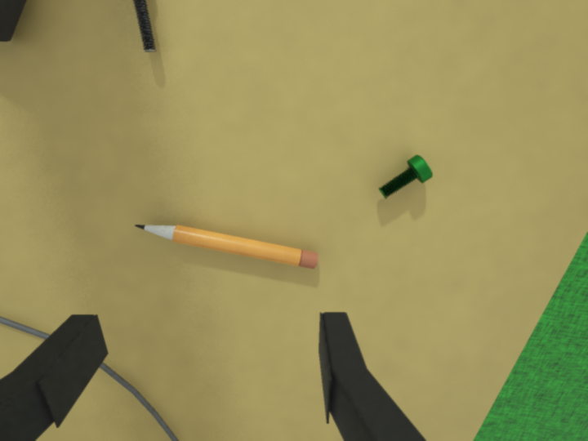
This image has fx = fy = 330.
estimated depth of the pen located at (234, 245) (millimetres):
194
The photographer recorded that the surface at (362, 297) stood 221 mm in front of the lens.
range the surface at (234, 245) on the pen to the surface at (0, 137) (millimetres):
140
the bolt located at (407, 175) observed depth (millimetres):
180
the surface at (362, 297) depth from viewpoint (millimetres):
221
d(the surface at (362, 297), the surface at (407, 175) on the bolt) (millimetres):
88
